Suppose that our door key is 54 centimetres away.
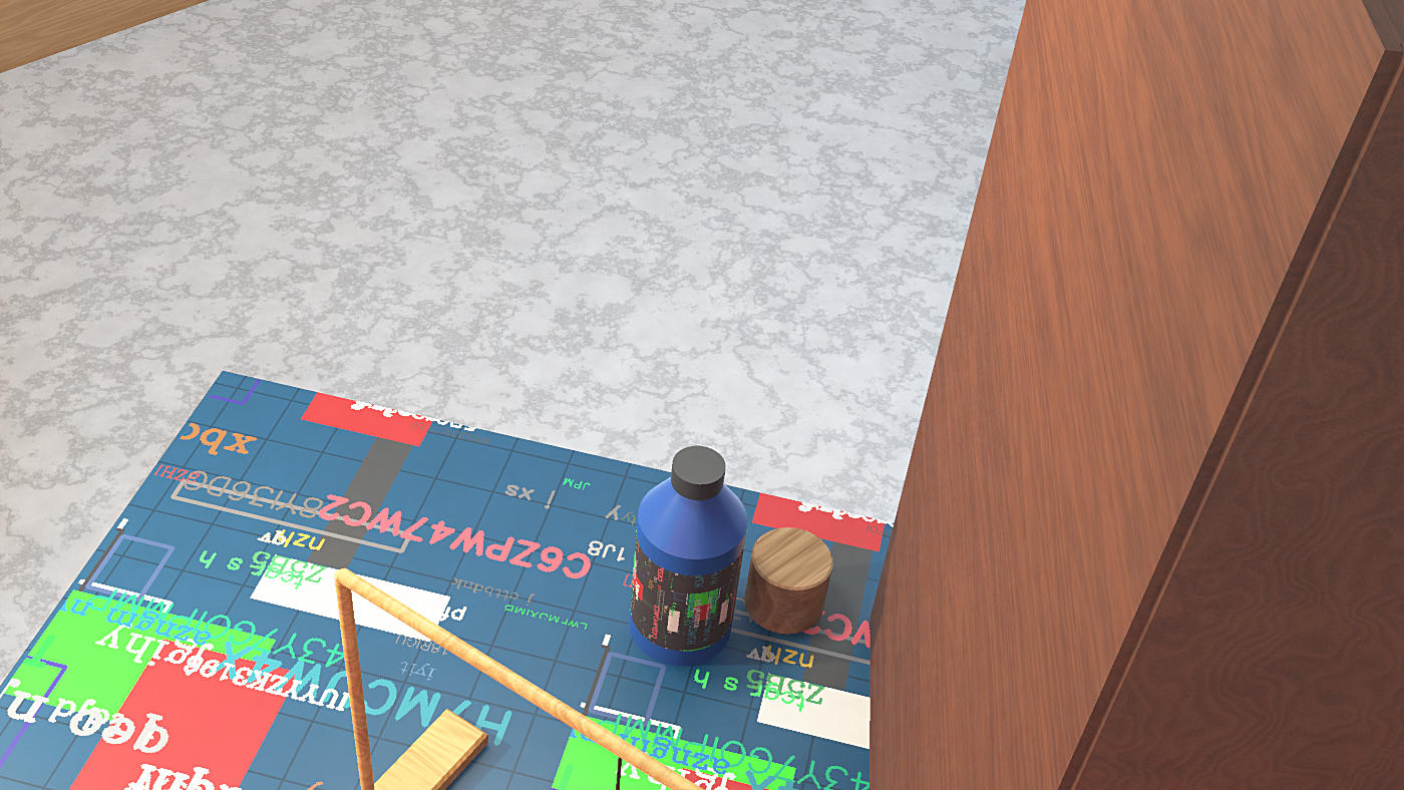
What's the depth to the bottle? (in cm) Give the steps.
True size: about 6.1 cm
Opposite edges: (635, 551), (741, 560)
Apparent size = sqrt((741 - 635)^2 + (560 - 551)^2) = 106 px
Focal length: about 1520 px
Distance from the camera = focal length * true size / apparent size = 1520 * 6.1 / 106 = 87.5 cm
